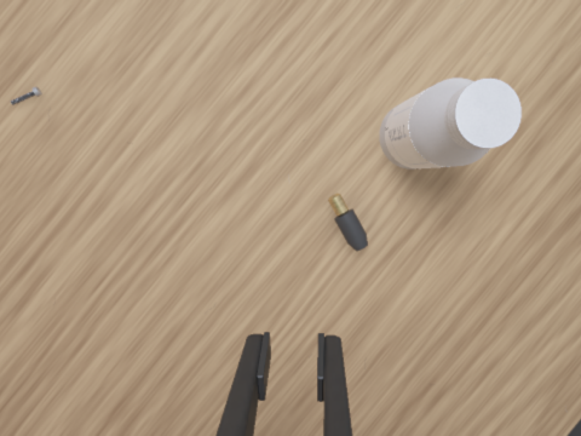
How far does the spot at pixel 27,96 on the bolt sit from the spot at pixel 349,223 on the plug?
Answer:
0.211 metres
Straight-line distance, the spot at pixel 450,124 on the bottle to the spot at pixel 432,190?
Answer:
0.114 metres
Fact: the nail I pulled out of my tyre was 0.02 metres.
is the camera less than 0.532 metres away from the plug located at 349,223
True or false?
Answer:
True
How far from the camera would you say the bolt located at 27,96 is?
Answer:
0.298 metres
